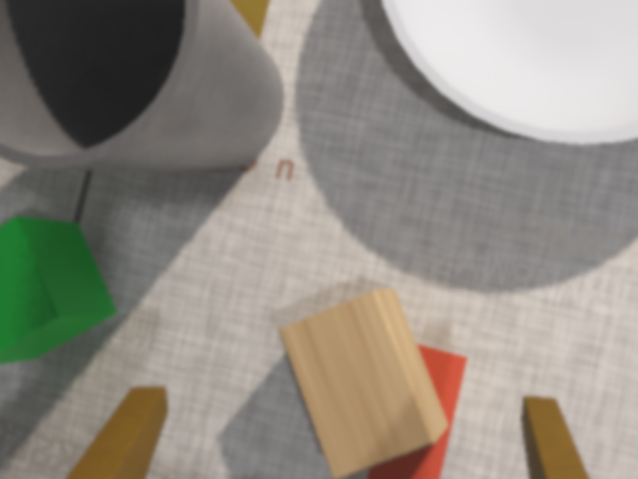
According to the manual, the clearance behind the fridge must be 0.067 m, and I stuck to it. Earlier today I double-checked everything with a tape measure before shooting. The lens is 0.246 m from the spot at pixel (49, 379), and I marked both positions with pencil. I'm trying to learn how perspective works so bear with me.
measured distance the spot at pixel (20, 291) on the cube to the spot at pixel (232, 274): 0.054 m.
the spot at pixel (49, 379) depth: 0.246 m.
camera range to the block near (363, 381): 0.194 m.
